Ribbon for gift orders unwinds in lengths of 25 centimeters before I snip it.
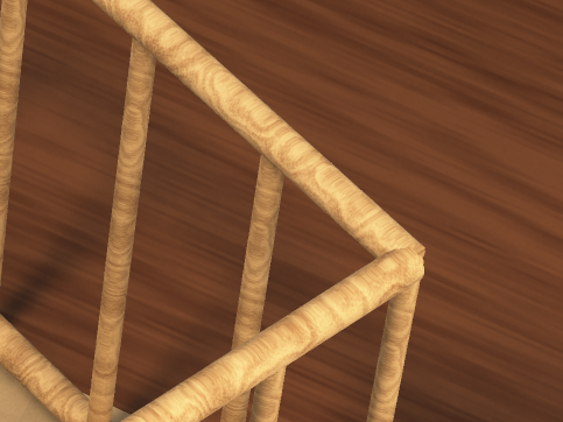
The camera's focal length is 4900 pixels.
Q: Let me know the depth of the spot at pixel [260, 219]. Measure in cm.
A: About 131 centimeters.
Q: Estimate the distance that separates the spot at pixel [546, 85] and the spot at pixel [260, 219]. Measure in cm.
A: About 28 centimeters apart.
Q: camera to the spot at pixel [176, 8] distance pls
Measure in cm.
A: That's 157 centimeters.
